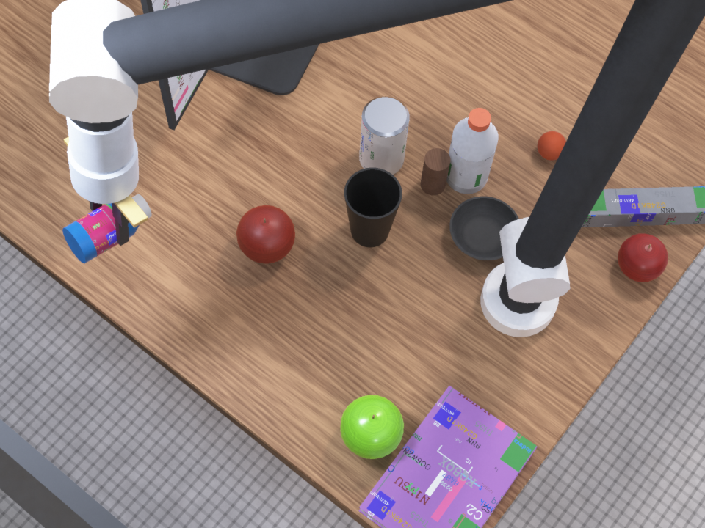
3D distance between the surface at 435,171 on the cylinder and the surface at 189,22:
67.6 centimetres
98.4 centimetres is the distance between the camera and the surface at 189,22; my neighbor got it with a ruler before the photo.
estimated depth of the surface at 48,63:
171.6 centimetres
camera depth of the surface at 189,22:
98.4 centimetres
